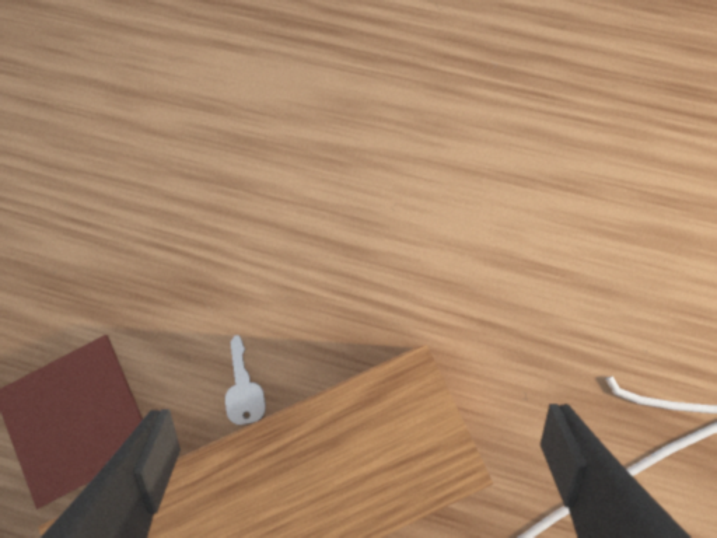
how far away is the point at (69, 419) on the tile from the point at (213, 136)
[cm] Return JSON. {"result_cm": 16.6}
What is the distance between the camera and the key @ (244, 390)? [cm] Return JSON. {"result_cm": 25.4}
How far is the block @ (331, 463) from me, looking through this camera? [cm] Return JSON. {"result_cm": 18.2}
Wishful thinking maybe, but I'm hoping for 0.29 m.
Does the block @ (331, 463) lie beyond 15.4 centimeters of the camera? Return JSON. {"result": true}
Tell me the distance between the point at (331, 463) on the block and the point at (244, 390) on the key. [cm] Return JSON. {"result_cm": 8.7}
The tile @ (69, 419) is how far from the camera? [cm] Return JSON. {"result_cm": 25.7}
